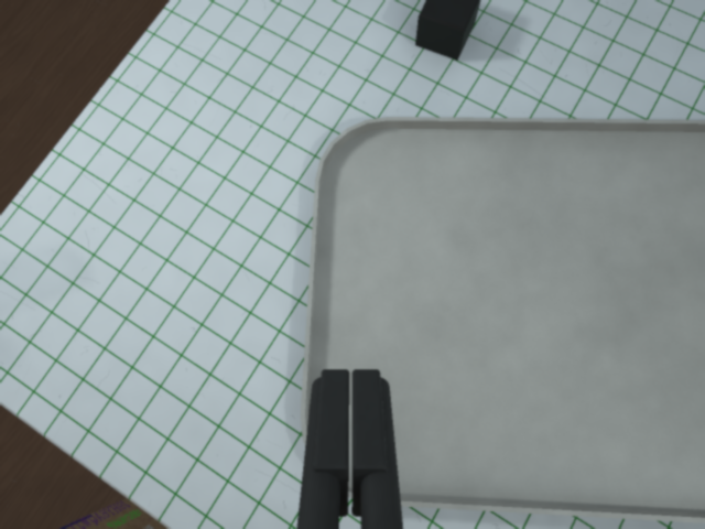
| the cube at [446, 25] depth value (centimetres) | 32.6 |
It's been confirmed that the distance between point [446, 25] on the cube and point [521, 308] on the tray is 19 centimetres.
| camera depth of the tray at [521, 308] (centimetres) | 31.4 |
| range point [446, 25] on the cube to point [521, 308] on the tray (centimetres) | 19 |
